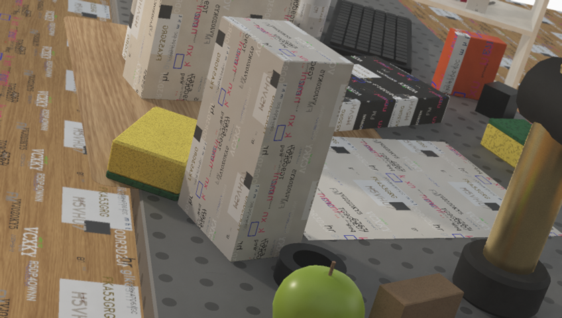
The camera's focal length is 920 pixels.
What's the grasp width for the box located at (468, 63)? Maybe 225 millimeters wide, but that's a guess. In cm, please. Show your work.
Depth ≈ 125.4 cm
Opposite edges: (440, 55), (496, 73)
Span in the image = √((496 - 440)² + (73 - 55)²) = 59 px
Real span = depth · span in the image / focal length = 125.4 · 59 / 920 = 8.0 cm
